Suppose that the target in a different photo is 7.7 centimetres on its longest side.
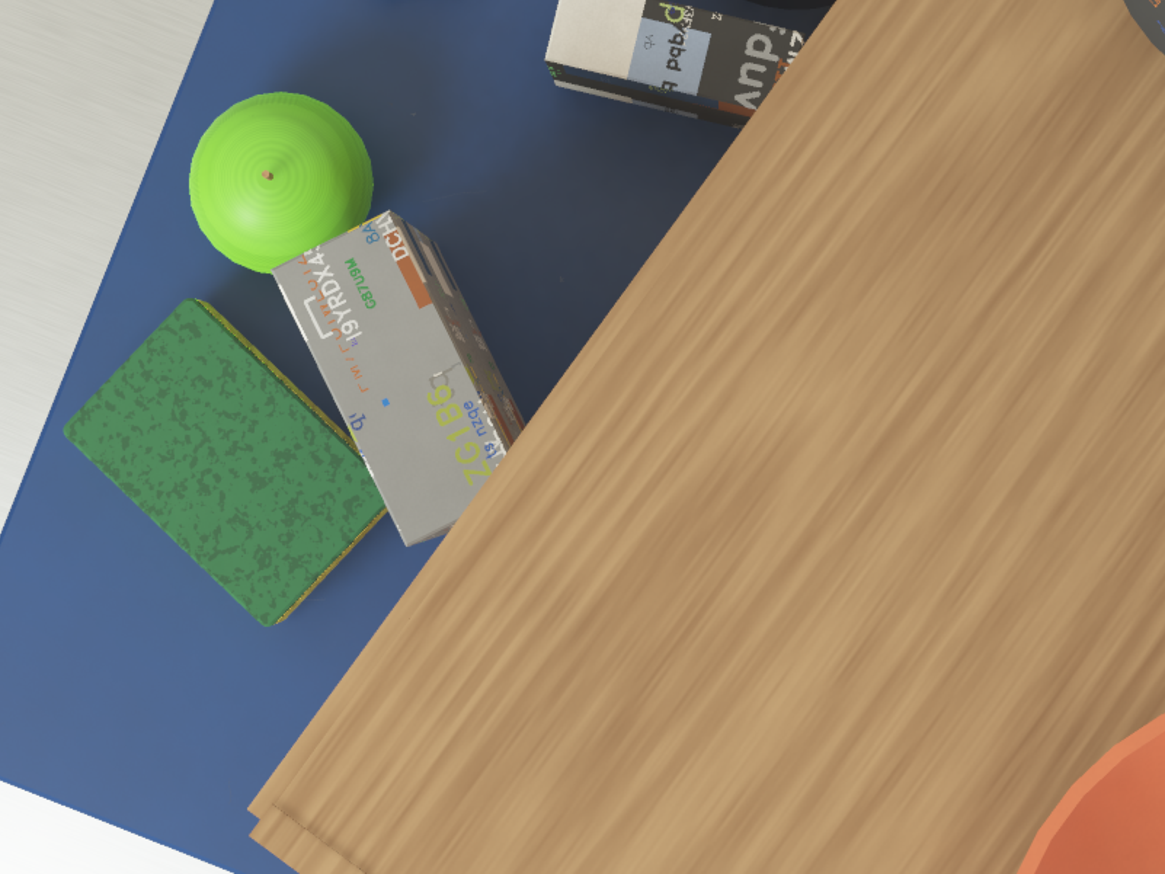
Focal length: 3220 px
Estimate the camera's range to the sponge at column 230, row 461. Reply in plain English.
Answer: Roughly 108.3 centimetres.
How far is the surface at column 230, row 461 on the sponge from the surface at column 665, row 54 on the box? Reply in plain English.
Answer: Straight line: 20.2 centimetres.
